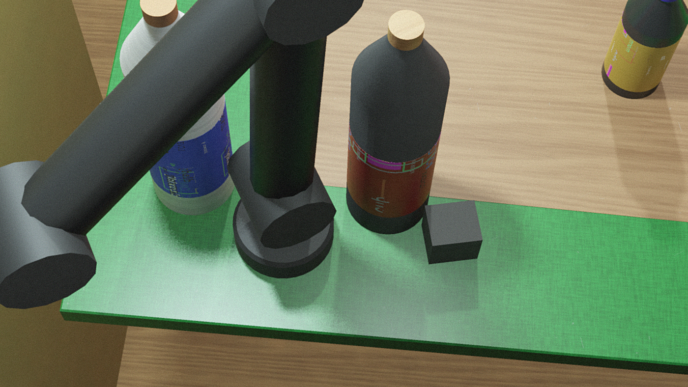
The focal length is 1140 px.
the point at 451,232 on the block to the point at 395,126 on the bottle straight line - 7.4 in
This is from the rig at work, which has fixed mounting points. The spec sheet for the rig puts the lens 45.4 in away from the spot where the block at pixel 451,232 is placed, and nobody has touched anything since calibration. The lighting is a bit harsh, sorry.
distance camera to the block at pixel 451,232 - 45.4 in
